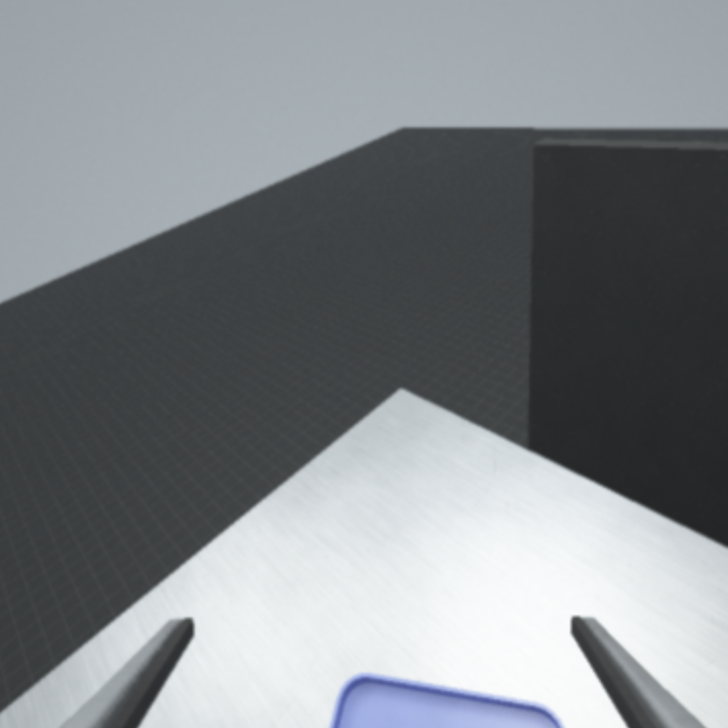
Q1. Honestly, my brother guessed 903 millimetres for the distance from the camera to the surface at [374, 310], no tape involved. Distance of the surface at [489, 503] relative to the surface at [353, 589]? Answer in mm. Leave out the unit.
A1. 125

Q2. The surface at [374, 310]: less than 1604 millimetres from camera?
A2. no

